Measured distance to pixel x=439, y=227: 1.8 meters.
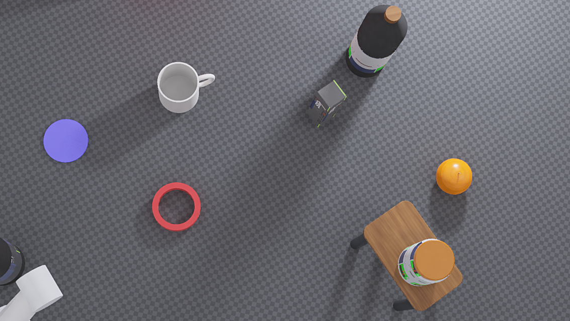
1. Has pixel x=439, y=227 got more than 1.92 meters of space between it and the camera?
nope
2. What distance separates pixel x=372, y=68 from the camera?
1.77 meters
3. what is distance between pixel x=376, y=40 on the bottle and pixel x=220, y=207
0.41 meters
